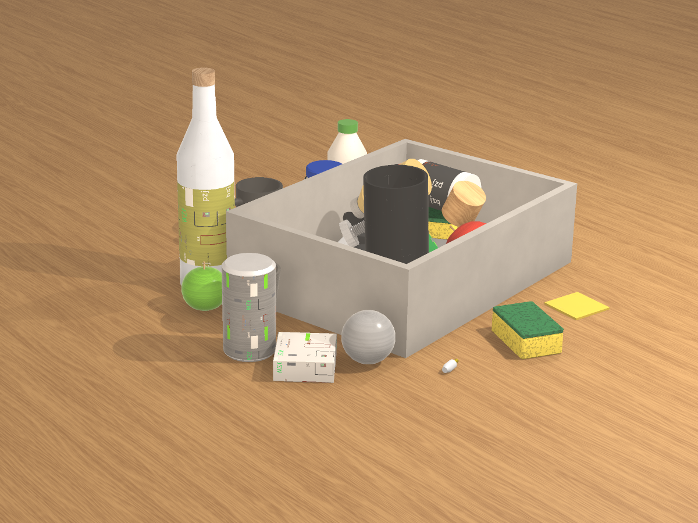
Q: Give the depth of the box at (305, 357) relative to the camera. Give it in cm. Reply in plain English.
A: 185 cm, roughly.
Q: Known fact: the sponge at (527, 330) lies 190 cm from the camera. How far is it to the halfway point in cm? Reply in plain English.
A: It works out to 95 cm.
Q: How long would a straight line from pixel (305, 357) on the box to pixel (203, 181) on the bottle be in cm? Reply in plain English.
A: I get 31 cm.
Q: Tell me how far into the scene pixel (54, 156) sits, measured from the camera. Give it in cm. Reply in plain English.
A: That's 257 cm.
